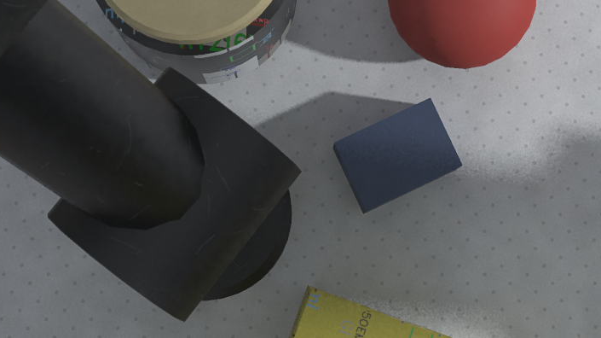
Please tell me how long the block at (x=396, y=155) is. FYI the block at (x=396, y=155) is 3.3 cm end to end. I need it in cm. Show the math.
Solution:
True size = 3.3 cm (your figure)
There's nothing to calculate: the length is 3.3 cm.
